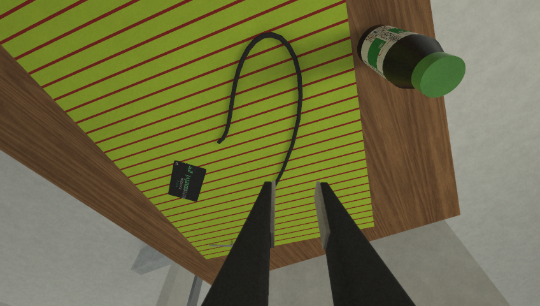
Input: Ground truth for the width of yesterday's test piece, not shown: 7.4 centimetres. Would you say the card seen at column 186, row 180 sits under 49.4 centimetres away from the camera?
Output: yes
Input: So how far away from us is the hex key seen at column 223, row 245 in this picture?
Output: 50.3 centimetres
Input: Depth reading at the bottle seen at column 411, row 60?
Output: 17.5 centimetres
